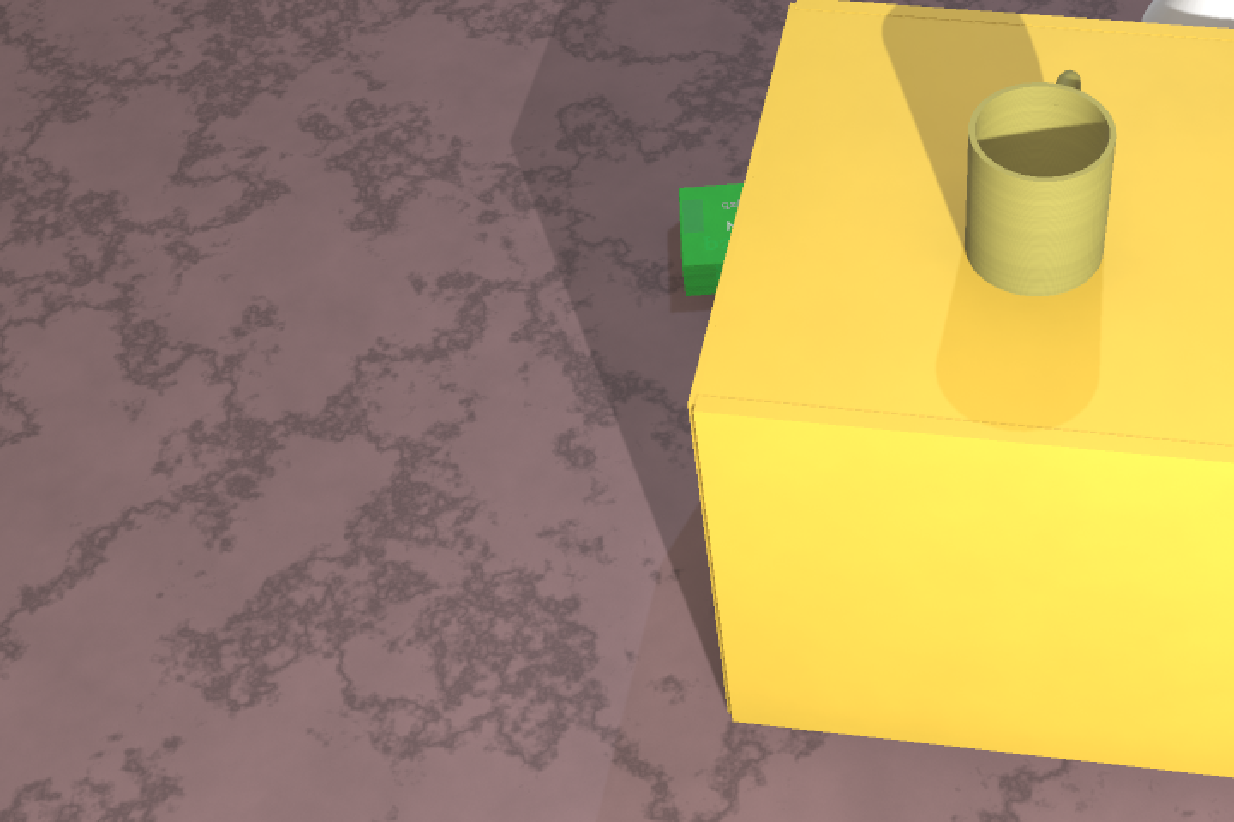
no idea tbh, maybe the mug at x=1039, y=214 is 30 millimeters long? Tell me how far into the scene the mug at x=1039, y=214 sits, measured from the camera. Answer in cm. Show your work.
Physical span ≈ 10.1 cm
Edges: (1036, 295), (1043, 83)
Span in the image = √((1043 - 1036)² + (295 - 83)²) = 212 px
Focal length ≈ 1910 px
Distance = focal length · physical span / span in the image = 1910 · 10.1 / 212 = 91.0 cm
